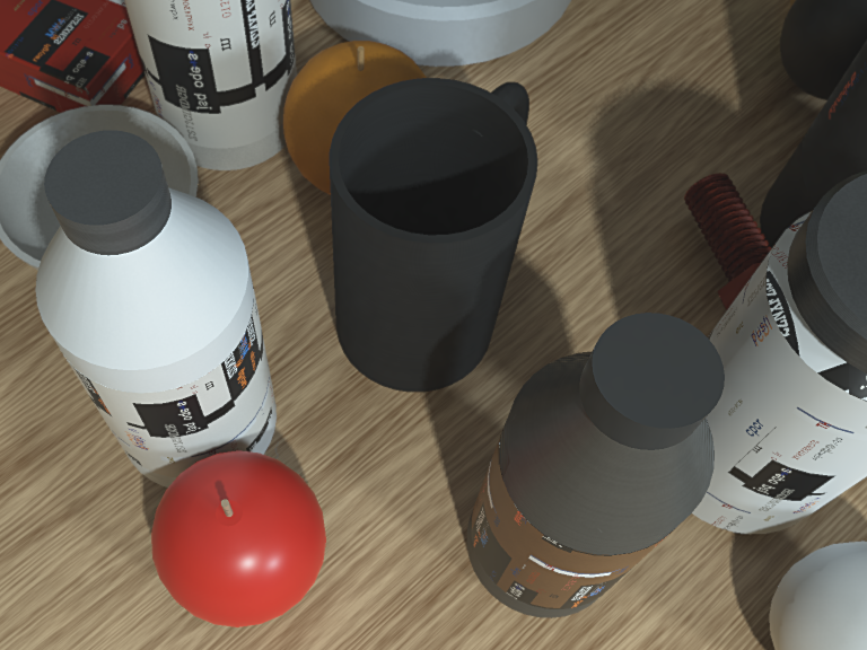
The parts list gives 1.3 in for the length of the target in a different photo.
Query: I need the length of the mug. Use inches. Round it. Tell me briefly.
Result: Roughly 5 in at its longest.
